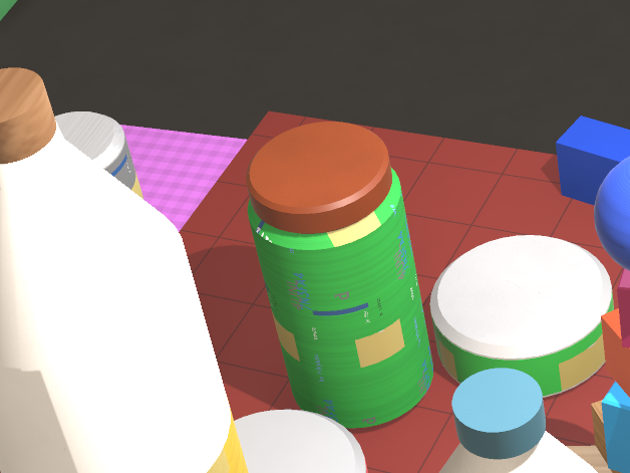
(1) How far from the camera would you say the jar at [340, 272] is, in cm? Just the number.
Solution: 84.1
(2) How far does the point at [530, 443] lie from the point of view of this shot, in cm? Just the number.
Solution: 64.3
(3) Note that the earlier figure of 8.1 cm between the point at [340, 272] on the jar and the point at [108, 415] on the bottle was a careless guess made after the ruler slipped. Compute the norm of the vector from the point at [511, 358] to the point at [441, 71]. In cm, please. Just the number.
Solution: 164.1
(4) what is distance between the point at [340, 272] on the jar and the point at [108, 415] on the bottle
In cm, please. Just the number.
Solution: 21.4
